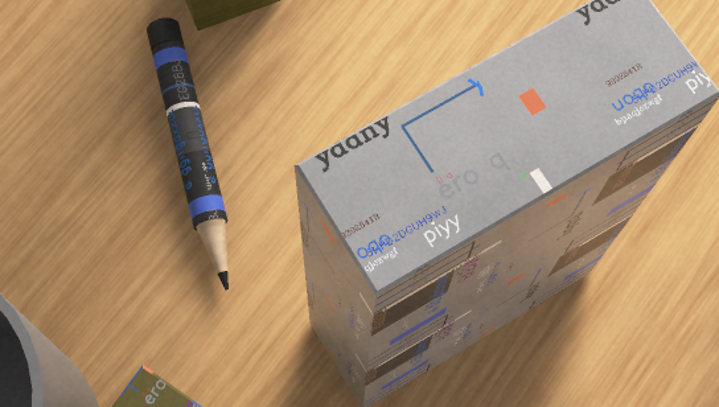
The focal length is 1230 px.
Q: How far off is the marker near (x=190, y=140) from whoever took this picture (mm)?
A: 454
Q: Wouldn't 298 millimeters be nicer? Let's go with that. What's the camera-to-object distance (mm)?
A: 454
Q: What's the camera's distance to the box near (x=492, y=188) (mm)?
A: 287
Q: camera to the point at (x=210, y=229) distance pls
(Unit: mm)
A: 445
